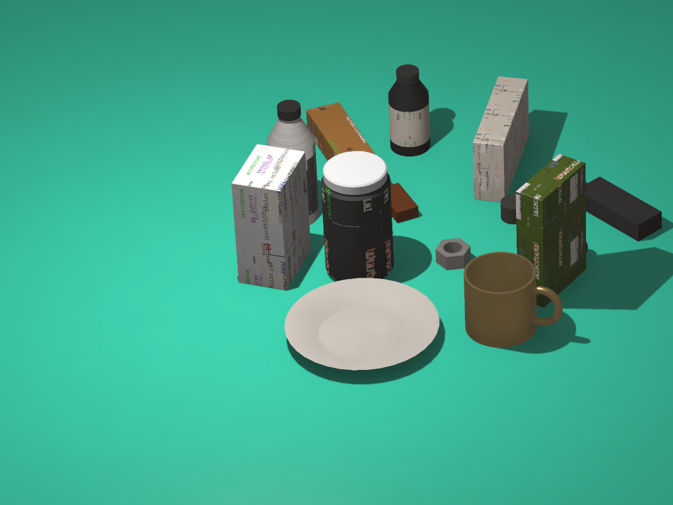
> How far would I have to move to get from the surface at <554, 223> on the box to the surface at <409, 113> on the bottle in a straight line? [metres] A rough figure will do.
around 0.4 meters
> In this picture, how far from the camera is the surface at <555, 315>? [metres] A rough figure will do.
around 4.4 meters
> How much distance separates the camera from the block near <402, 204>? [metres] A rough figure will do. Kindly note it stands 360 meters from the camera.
Roughly 4.6 meters. The 360 meters figure must have the wrong number or unit.
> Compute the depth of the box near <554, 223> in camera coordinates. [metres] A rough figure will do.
around 4.4 meters
